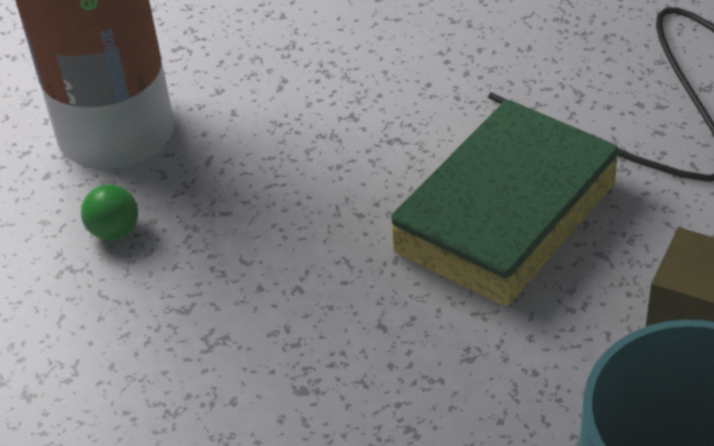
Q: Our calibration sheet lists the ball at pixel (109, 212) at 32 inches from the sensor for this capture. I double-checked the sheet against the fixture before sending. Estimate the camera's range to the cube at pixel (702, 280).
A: The cube at pixel (702, 280) is at a depth of 28.5 inches.
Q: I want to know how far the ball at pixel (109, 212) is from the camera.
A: Measured from the camera, the ball at pixel (109, 212) is 32 inches away.
